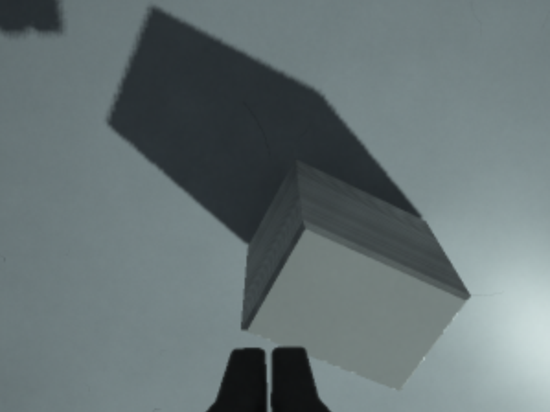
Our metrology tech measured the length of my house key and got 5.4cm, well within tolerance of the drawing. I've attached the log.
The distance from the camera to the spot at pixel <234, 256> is 20.9cm.
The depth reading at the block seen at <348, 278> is 15.1cm.
